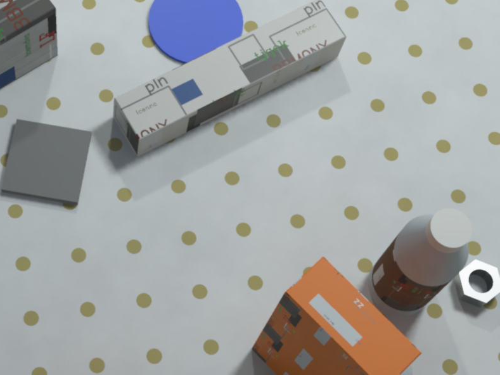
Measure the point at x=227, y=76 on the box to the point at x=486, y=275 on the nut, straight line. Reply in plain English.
Around 272 millimetres.
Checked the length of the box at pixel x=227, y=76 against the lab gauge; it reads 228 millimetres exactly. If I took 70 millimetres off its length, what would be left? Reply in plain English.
That would be 158 millimetres.
